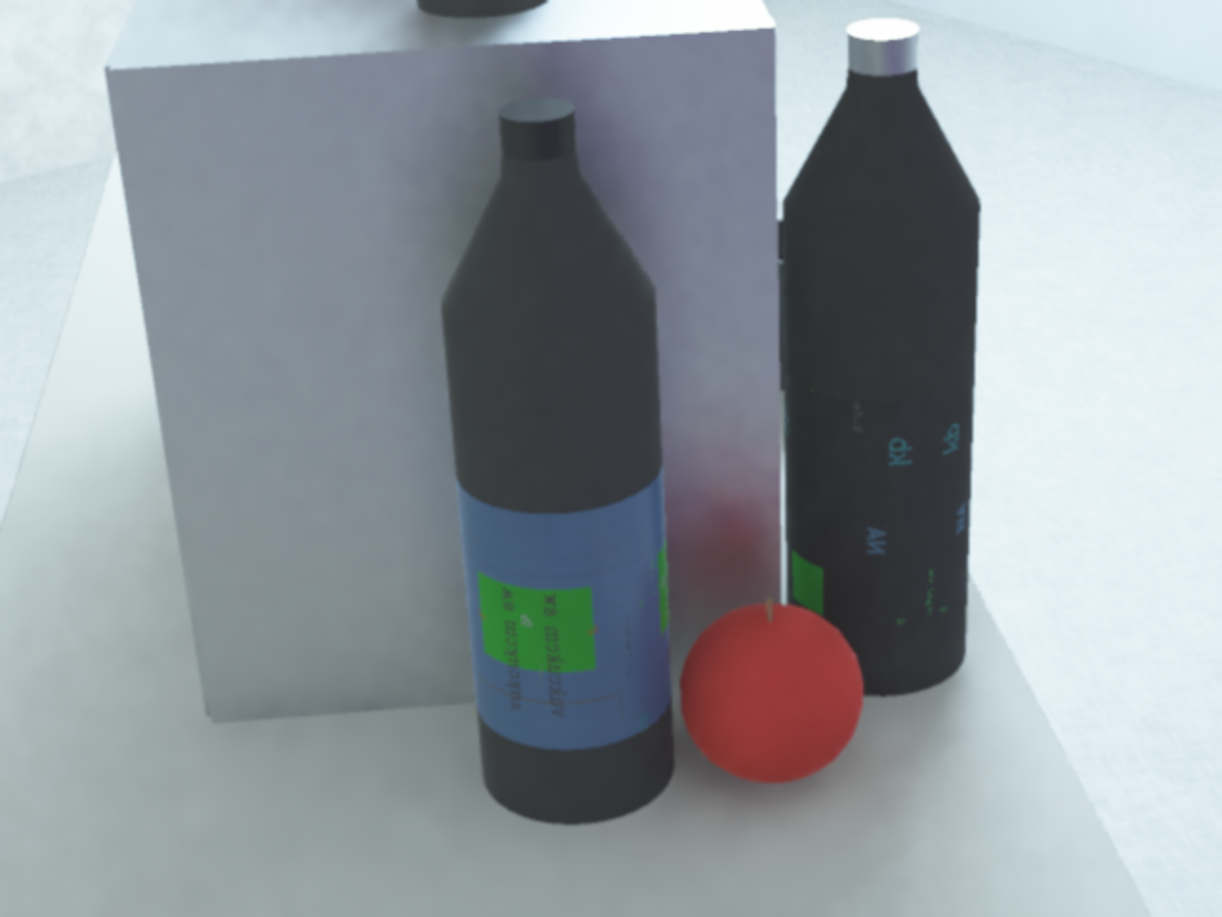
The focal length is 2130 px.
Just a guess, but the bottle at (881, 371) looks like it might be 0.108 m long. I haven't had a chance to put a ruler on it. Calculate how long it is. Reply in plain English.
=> The true length of the bottle at (881, 371), not its pixel size, is 0.316 m.
